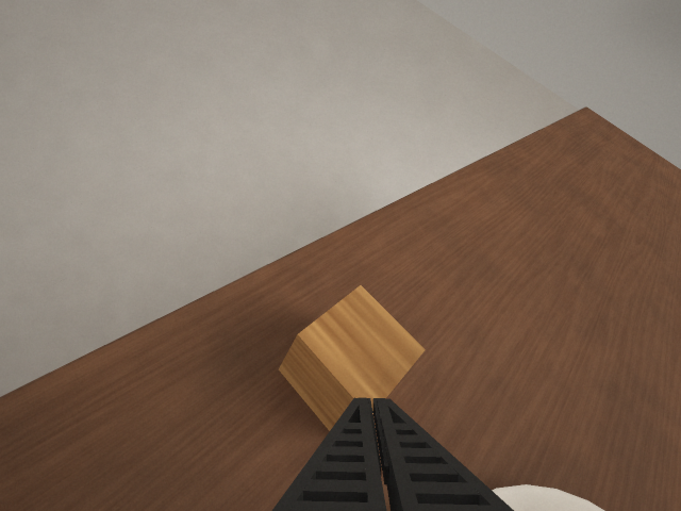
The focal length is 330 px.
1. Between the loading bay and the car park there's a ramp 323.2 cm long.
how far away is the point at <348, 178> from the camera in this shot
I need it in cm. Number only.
143.5
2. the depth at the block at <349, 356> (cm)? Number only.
13.7
